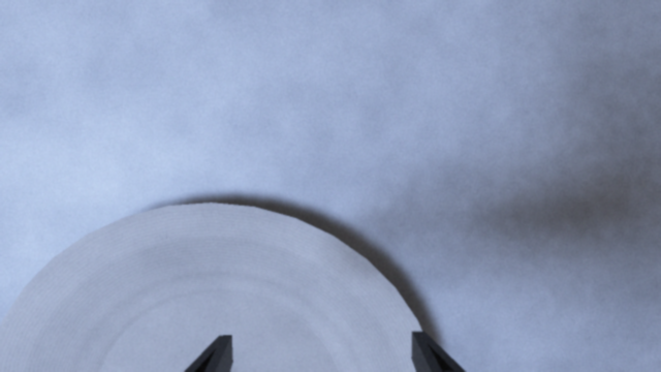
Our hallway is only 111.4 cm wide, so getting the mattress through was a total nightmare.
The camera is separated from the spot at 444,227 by 24.7 cm.
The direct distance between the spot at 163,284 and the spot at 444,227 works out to 16 cm.
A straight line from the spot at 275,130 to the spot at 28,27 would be 13.8 cm long.
